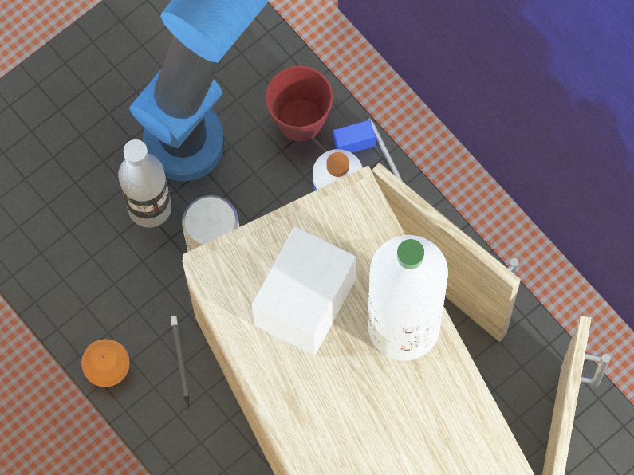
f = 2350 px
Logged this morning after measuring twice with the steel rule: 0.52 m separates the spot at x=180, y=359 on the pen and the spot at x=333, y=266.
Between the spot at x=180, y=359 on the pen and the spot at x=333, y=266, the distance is 0.52 m.
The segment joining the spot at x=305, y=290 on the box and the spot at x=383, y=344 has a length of 0.15 m.
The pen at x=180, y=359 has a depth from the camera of 3.92 m.
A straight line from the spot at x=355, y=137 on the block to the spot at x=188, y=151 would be 0.28 m long.
